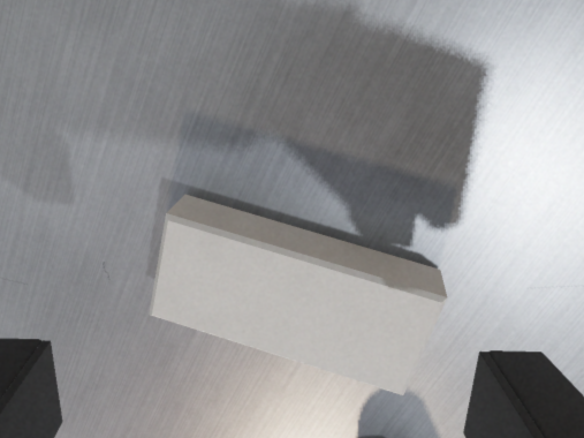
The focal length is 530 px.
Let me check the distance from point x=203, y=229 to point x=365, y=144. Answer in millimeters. 45
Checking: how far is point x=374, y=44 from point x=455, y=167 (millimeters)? 35
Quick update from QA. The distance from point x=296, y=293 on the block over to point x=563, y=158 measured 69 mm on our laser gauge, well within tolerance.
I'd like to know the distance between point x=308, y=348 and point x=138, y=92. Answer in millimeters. 78
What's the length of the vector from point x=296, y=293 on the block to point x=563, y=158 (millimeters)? 69
